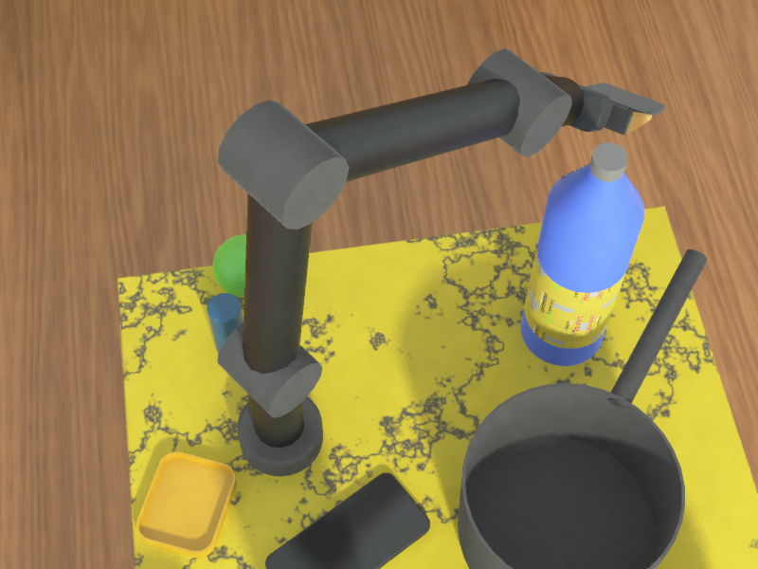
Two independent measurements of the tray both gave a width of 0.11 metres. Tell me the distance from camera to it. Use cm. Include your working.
True span ≈ 11.0 cm (as stated)
Edge pixels: (149, 491), (224, 517)
Apparent span = sqrt((224 - 149)^2 + (517 - 491)^2) = 79 px
Focal length ≈ 1250 px
Distance from the camera = focal length * true span / apparent span = 1250 * 11.0 / 79 = 174.1 cm
